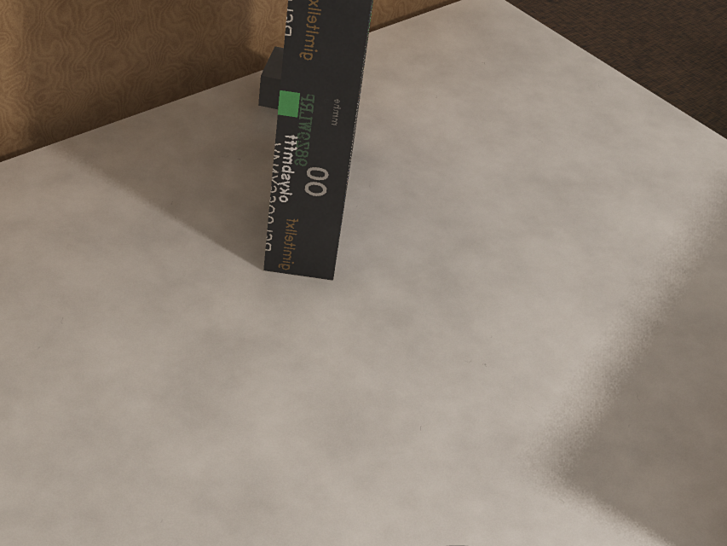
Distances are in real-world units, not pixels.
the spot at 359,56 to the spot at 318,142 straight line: 7.4 centimeters.
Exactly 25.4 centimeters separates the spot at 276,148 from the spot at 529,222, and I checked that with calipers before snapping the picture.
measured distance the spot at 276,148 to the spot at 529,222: 25.4 centimeters.
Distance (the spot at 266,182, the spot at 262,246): 8.1 centimeters.
